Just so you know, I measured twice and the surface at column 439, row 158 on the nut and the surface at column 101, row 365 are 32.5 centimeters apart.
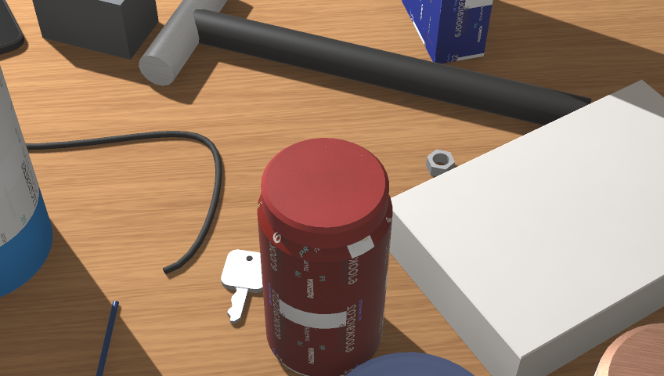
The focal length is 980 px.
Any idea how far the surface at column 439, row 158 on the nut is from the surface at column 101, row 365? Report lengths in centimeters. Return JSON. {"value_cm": 32.5}
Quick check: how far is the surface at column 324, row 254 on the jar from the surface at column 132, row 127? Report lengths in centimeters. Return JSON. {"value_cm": 33.5}
